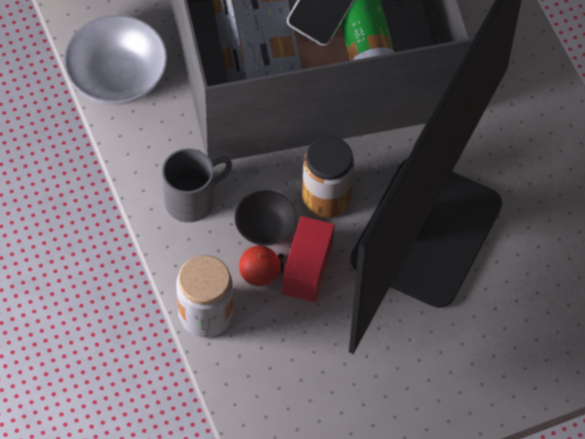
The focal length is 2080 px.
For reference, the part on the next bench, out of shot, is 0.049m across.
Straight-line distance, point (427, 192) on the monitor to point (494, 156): 0.29m.
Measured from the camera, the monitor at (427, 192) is 2.97m away.
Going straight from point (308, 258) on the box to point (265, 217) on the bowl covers 0.13m.
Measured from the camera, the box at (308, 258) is 3.06m away.
